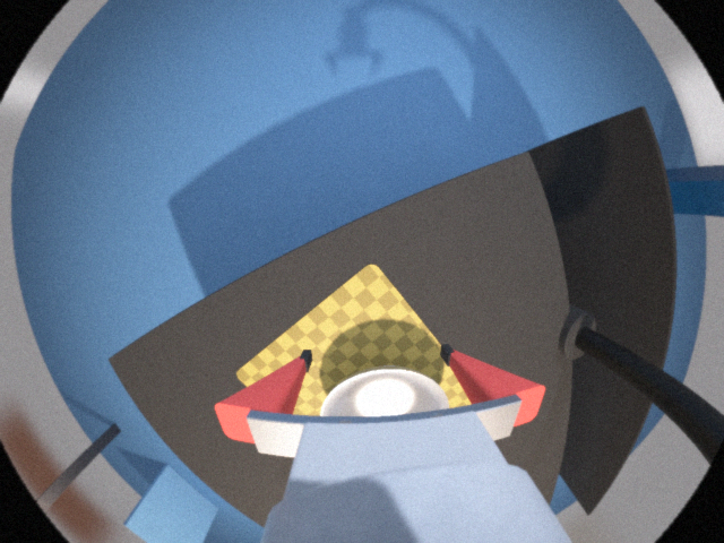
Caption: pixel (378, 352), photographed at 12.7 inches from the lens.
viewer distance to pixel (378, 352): 12.7 inches
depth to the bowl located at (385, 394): 13 inches
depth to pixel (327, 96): 31.4 inches
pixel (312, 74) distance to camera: 30.6 inches
